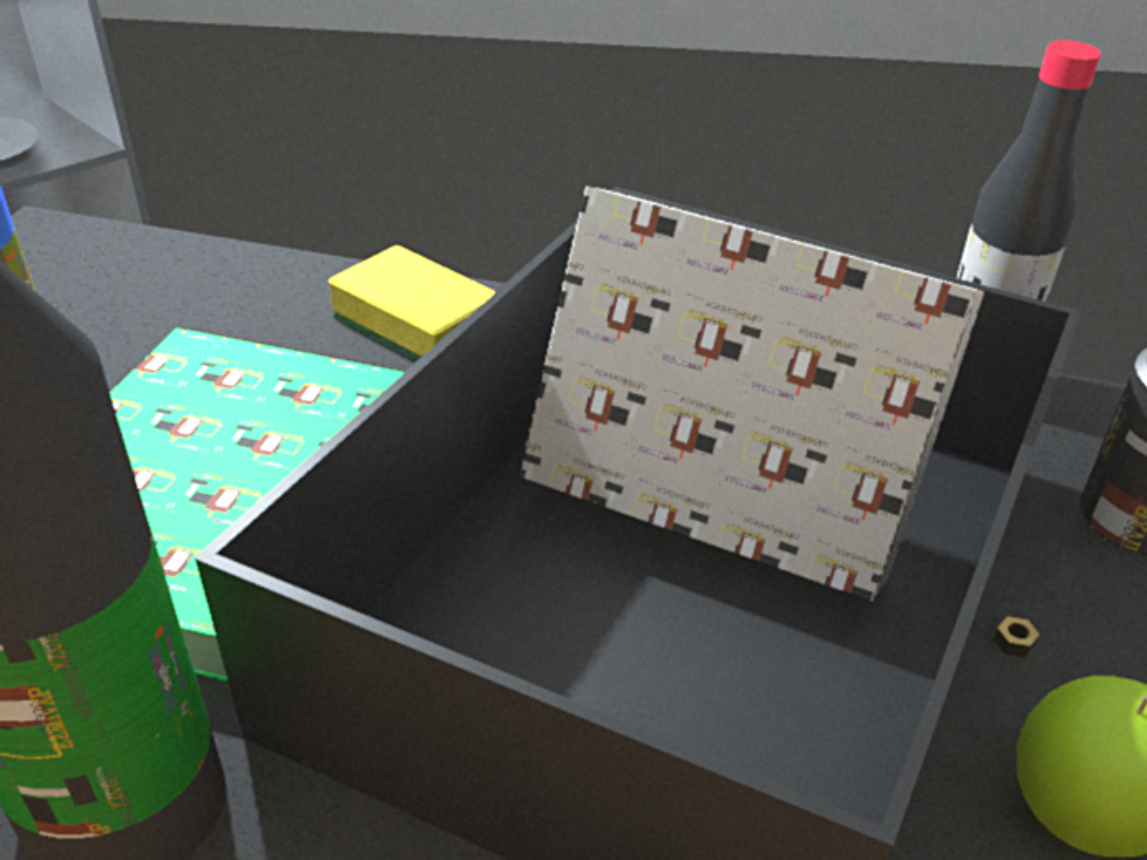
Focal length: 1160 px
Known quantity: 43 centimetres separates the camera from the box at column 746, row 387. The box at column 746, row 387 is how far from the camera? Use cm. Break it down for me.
Depth ≈ 43.0 cm, as given
Answer: 43.0 cm
